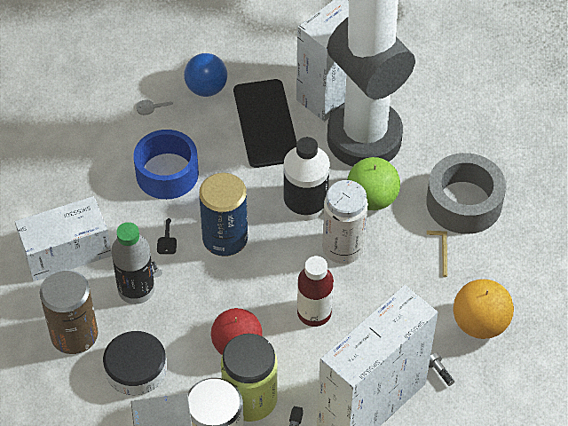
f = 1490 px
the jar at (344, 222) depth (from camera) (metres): 2.04
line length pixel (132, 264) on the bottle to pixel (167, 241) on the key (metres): 0.15
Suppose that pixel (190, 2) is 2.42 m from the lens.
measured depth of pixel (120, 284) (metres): 2.06
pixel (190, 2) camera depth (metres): 2.42
